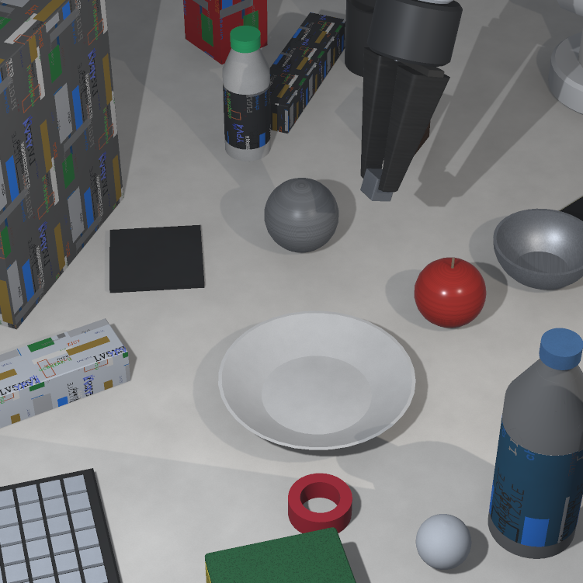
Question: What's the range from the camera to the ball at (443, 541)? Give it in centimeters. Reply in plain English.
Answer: Close to 112.6 centimetres.

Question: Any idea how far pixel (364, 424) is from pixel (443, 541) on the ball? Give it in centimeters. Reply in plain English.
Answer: Just about 16.3 centimetres.

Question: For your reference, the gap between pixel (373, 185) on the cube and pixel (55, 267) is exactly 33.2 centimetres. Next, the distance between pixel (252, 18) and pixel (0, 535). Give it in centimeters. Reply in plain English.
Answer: It comes to 78.4 centimetres.

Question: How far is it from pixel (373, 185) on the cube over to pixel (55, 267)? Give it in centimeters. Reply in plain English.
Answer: Using the given value, 33.2 centimetres.

